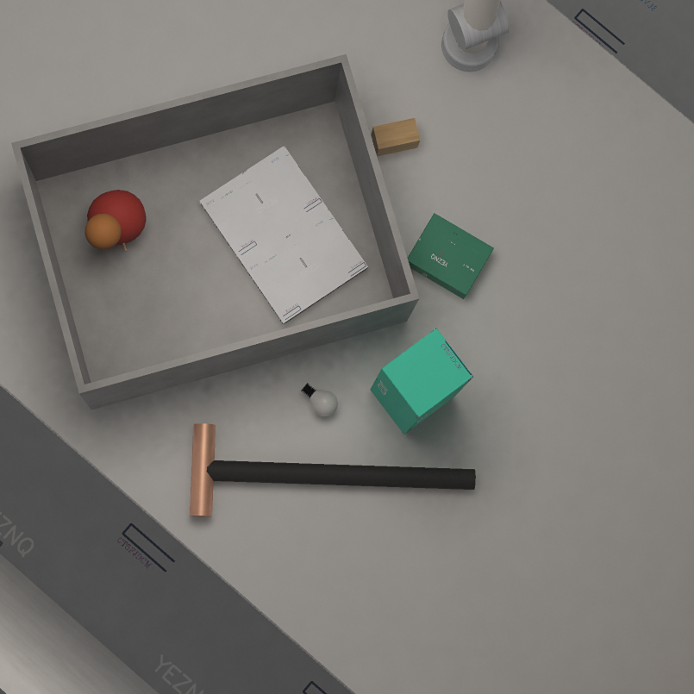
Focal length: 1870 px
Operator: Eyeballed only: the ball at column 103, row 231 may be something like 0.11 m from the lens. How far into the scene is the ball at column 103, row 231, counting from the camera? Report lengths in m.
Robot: 2.19 m.
